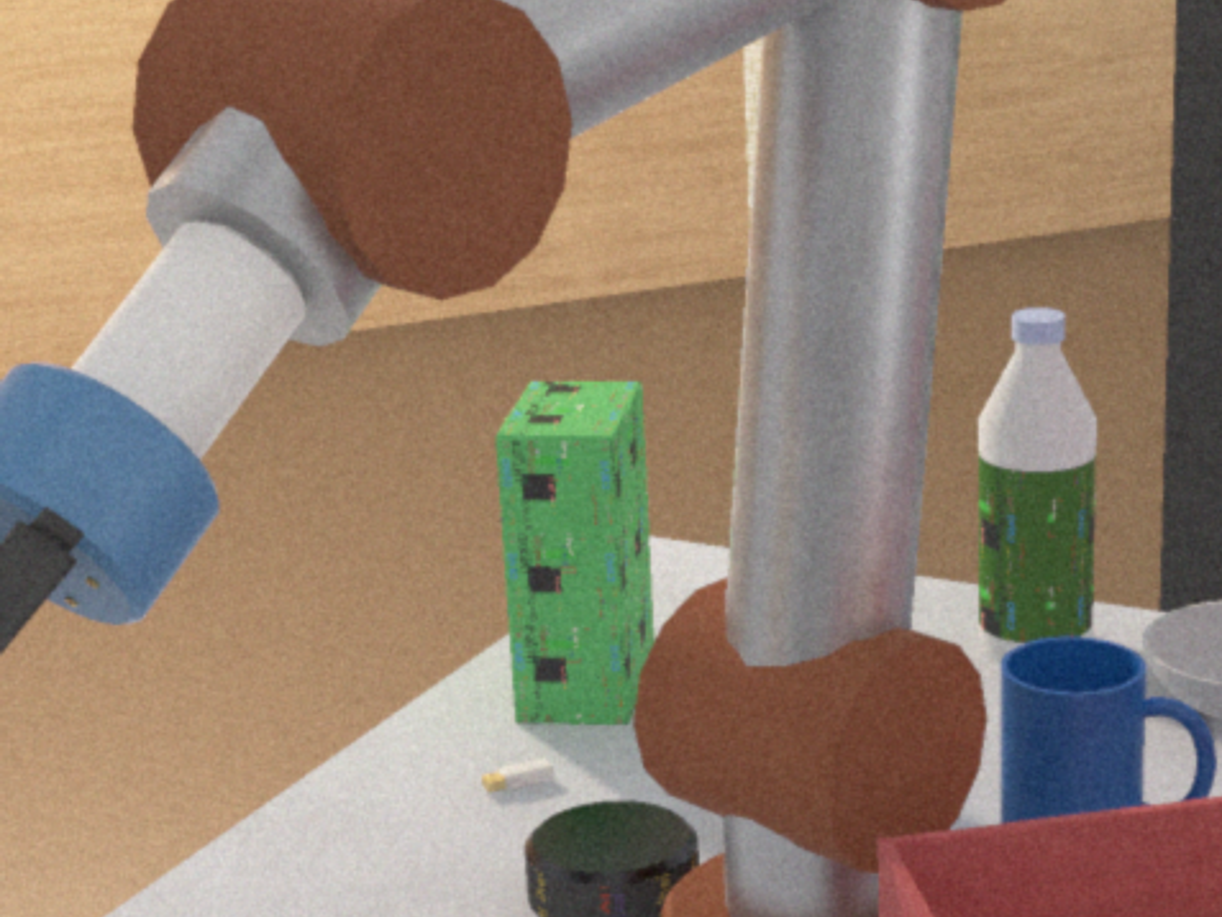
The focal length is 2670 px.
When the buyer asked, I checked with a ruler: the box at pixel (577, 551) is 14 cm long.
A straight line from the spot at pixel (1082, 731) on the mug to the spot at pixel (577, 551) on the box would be 24 cm long.
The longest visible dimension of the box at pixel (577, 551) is 14 cm.
